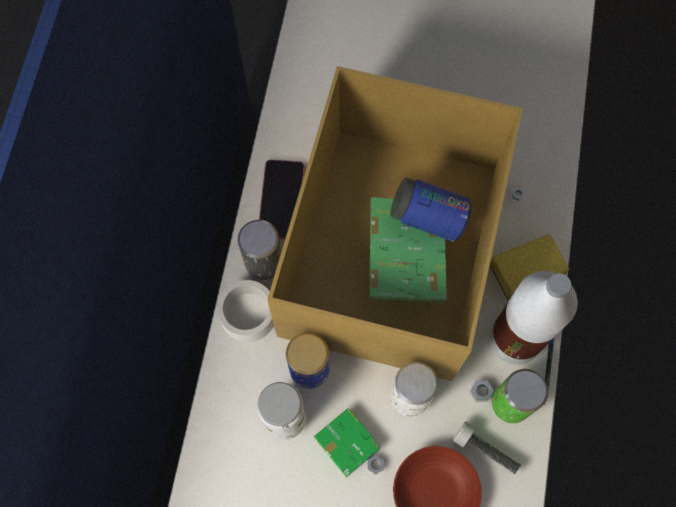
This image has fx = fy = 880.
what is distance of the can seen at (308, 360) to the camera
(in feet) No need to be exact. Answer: 4 feet
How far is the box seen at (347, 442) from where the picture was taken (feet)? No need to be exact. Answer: 5 feet
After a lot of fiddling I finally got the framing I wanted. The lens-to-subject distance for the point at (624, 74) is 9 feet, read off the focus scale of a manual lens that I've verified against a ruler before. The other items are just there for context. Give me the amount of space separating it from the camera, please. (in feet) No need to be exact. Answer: 9 feet
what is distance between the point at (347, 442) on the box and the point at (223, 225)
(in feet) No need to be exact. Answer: 4 feet
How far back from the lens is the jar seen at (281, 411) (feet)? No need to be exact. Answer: 5 feet
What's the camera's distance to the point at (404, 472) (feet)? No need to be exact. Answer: 5 feet
